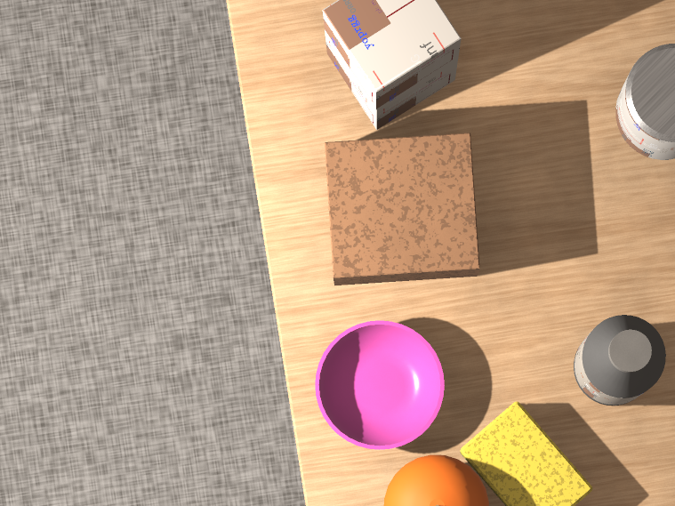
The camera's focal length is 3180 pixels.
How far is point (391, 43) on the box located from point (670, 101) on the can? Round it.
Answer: About 0.2 m
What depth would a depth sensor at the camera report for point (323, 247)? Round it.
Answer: About 2.4 m
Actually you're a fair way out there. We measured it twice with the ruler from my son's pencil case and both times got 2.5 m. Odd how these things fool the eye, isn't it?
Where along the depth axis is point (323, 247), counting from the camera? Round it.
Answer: 2.5 m
